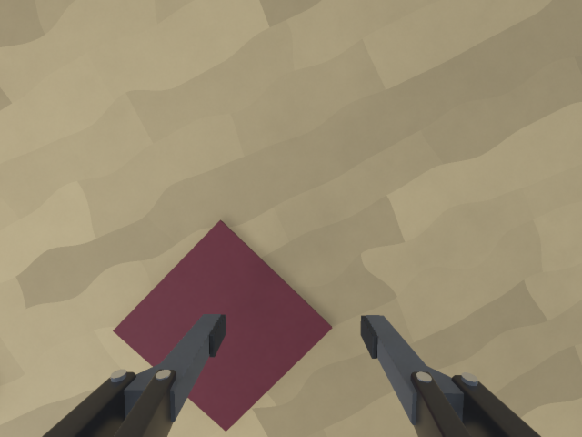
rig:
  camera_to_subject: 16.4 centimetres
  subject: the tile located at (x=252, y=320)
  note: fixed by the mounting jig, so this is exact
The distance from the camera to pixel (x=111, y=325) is 16.6 centimetres.
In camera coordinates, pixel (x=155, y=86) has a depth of 15.5 centimetres.
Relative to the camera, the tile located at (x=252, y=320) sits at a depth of 16.4 centimetres.
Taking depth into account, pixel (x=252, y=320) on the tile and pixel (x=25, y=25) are 21.9 centimetres apart.
